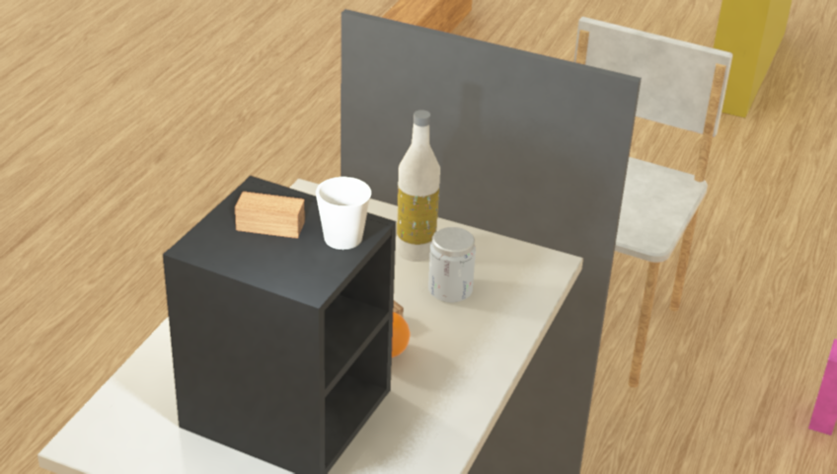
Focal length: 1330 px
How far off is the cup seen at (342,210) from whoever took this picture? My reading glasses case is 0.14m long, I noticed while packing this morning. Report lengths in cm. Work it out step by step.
Real size ≈ 6.7 cm
Edge pixels: (320, 213), (366, 213)
Size in pixels = 366 − 320 = 46 px
Distance from the camera = focal length × real size ÷ size in pixels = 1330 × 6.7 ÷ 46 = 193.7 cm
